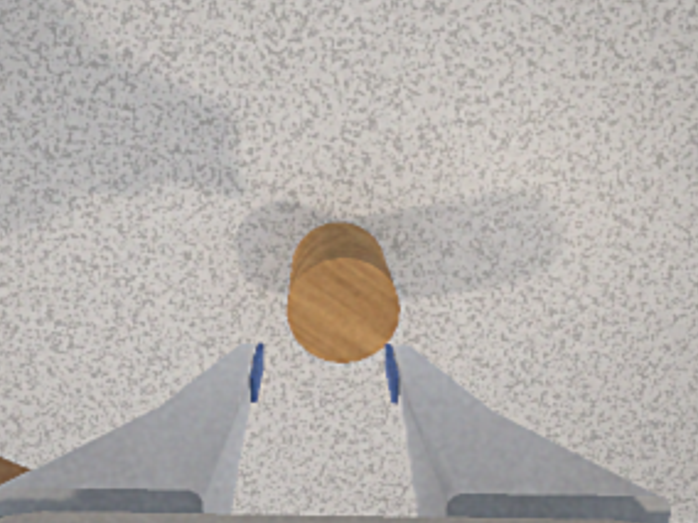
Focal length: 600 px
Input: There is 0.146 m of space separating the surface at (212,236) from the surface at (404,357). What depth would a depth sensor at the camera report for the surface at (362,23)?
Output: That's 0.256 m.
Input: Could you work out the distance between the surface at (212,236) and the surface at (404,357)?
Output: 0.146 m, going by the figure you gave.
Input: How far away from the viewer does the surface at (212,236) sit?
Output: 0.286 m.
